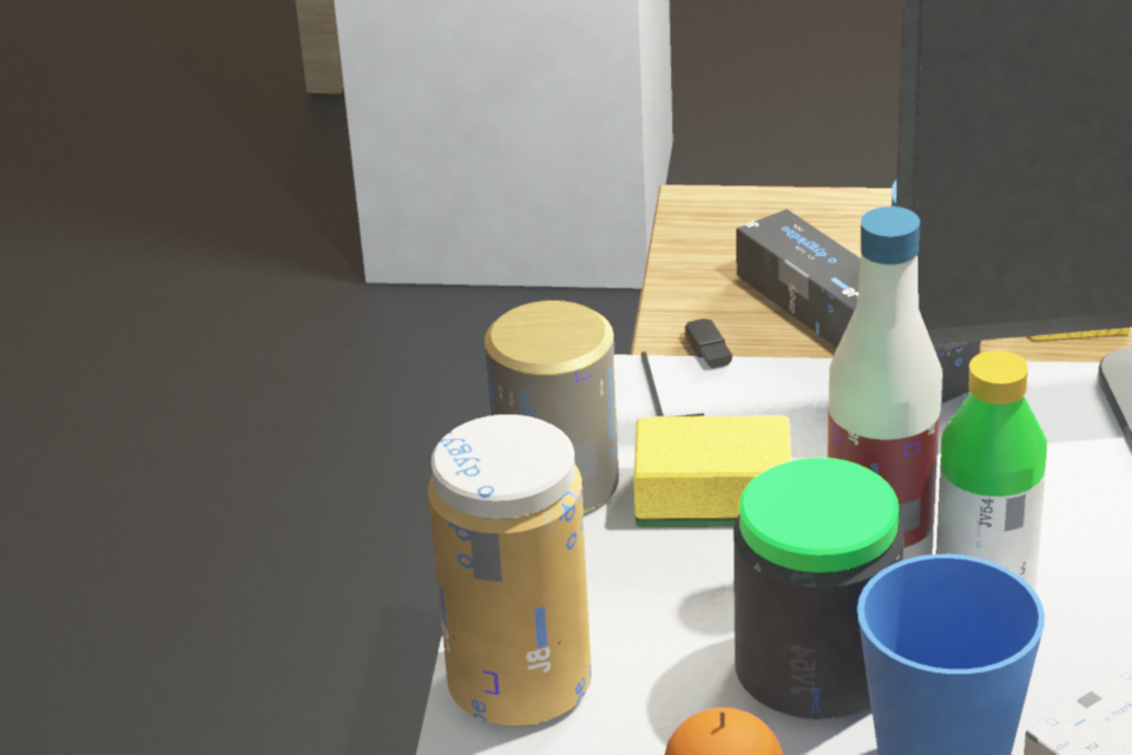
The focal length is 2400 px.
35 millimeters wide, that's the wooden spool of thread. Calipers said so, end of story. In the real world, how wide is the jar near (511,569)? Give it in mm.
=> 76 millimeters or so.
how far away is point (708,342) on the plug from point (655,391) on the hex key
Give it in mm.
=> It comes to 56 millimeters.
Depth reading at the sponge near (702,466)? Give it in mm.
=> Close to 1381 millimeters.
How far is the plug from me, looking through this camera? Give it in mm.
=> About 1538 millimeters.
